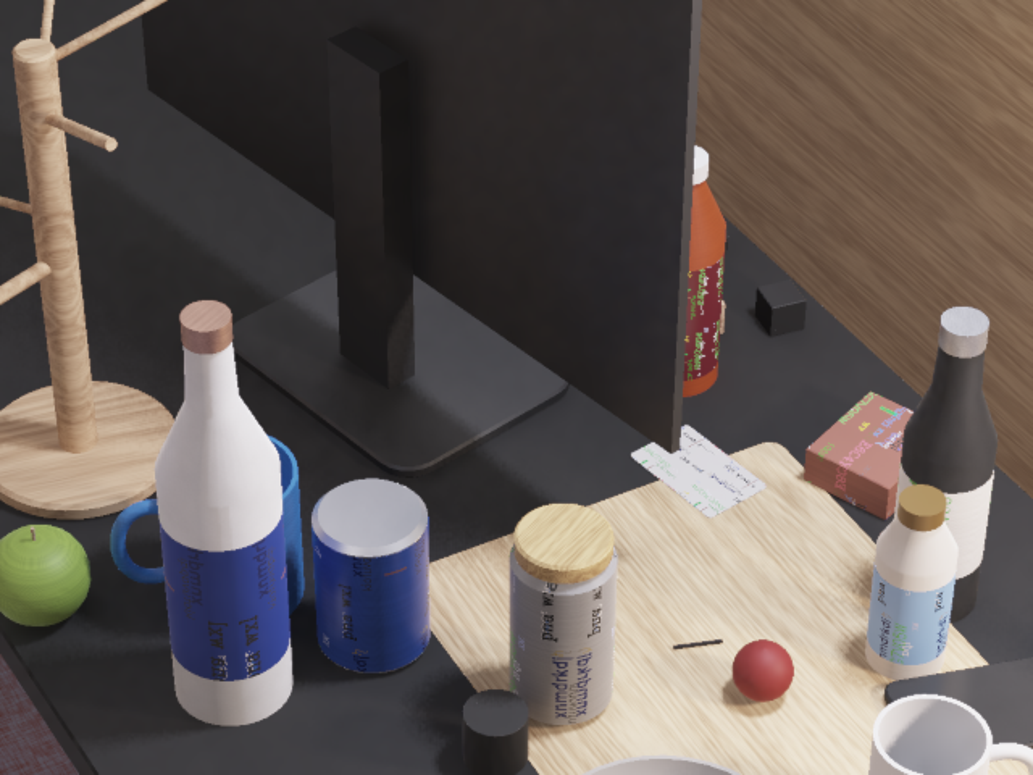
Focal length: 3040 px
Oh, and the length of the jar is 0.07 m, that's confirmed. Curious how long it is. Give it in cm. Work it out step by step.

Actual size ≈ 7.0 cm (as stated)
There's nothing to calculate: the length is 7.0 cm.
